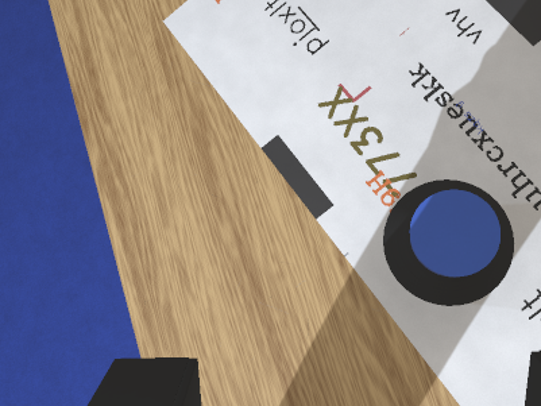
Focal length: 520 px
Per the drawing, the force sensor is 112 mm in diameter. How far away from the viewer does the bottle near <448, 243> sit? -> About 173 mm.
